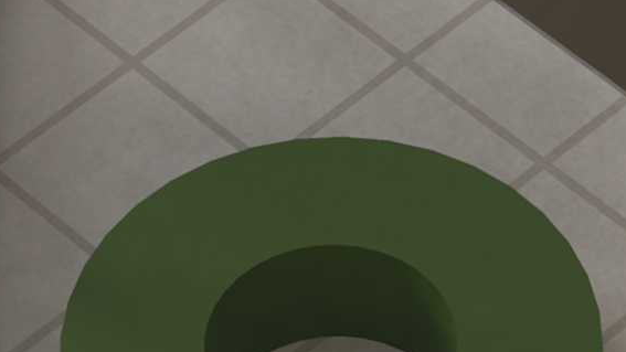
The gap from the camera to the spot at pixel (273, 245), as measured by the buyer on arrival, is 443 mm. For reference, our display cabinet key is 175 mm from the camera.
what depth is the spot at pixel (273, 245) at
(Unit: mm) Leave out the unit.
443
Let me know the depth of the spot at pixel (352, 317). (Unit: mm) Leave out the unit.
451
